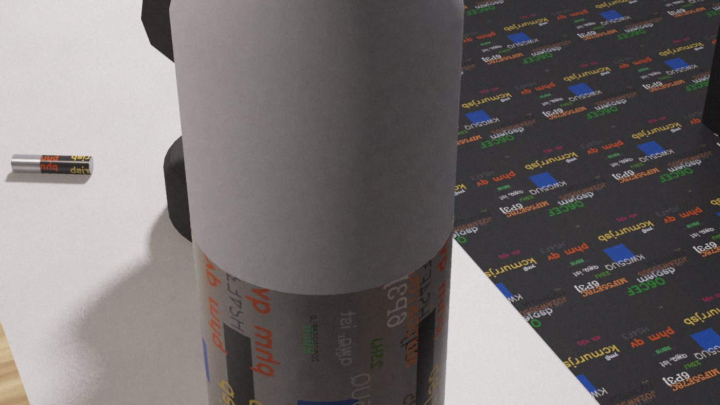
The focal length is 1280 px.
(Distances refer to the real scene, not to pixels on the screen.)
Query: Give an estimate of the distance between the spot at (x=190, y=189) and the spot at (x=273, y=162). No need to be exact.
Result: 0.05 m or so.
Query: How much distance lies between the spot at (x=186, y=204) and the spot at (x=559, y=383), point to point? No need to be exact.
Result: They're about 0.21 m apart.
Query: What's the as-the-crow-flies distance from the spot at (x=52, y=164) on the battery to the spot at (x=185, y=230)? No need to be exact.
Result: I get 0.1 m.
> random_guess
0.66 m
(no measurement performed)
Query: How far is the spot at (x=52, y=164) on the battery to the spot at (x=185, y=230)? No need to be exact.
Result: My estimate is 0.1 m.
